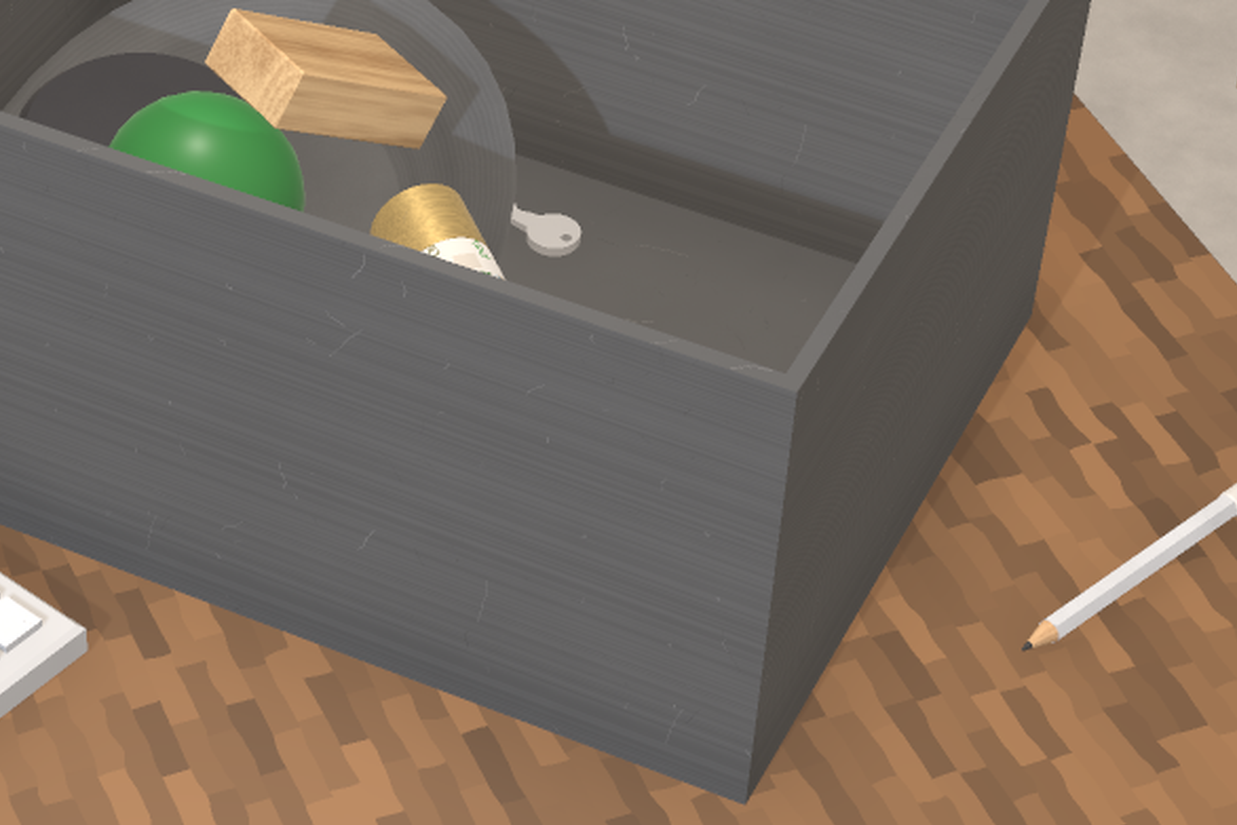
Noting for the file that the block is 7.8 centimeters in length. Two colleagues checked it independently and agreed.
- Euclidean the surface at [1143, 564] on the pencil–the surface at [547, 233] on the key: 24.6 centimeters.
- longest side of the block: 7.8 centimeters.
